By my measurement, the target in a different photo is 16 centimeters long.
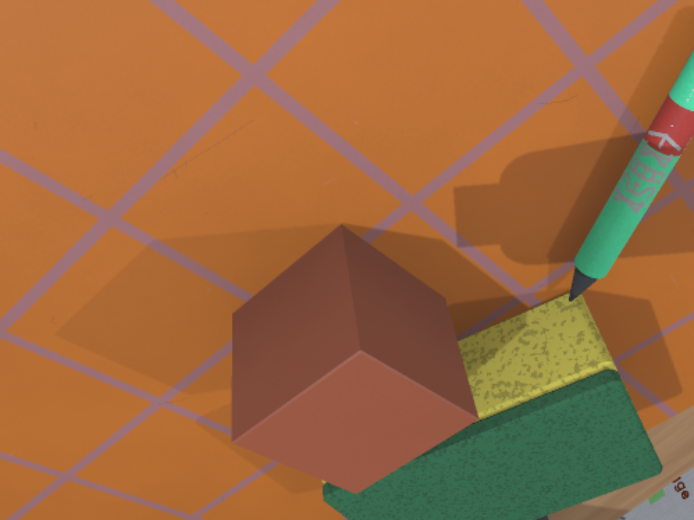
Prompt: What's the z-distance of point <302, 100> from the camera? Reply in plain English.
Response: It's about 17.8 centimeters away.

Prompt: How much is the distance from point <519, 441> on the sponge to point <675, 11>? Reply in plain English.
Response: I'd say 12.8 centimeters.

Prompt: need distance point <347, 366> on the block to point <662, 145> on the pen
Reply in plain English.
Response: About 10 centimeters.

